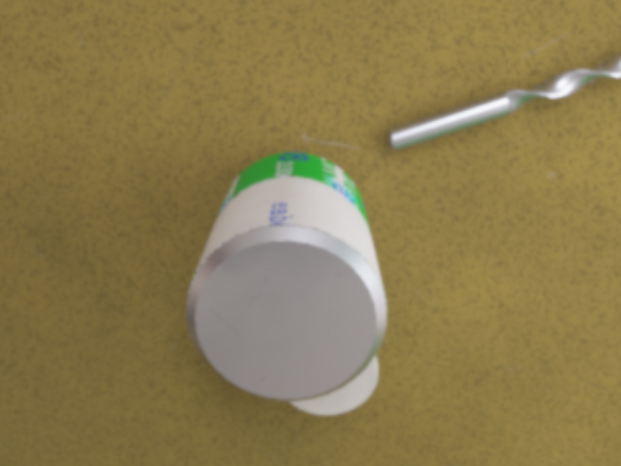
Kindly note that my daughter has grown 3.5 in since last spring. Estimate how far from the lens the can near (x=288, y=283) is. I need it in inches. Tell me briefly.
The camera is 8.5 in from the can near (x=288, y=283).
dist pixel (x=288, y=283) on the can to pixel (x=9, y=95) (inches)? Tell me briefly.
About 7.2 in apart.
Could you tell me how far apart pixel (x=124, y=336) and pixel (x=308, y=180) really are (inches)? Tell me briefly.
Roughly 6.3 in in a straight line.
